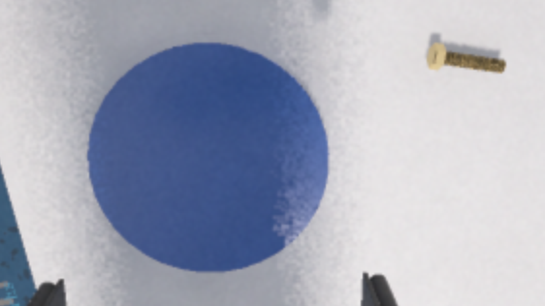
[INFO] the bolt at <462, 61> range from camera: 217 millimetres.
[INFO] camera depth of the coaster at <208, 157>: 229 millimetres.
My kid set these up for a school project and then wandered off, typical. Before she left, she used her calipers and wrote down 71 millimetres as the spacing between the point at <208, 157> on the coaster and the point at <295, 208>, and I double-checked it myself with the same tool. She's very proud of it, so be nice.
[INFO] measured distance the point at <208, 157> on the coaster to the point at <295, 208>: 71 millimetres.
